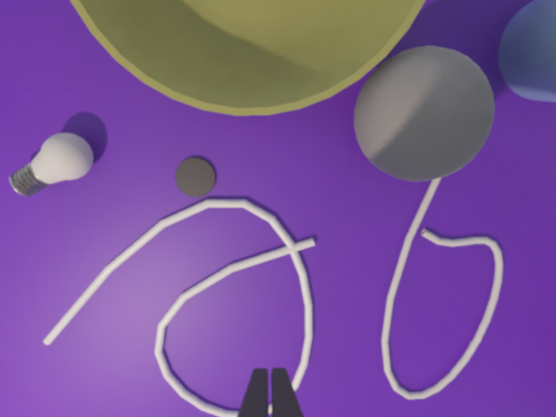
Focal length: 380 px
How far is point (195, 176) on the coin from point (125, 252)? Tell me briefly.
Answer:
About 0.057 metres.
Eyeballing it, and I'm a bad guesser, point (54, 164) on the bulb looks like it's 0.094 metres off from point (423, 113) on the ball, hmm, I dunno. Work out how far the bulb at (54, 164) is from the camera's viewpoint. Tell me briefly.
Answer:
Somewhere near 0.178 metres.
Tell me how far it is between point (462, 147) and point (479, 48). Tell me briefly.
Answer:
My estimate is 0.075 metres.
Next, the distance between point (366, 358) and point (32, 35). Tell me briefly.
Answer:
I get 0.247 metres.
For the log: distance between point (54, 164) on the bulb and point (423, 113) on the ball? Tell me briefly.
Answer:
I'd say 0.163 metres.
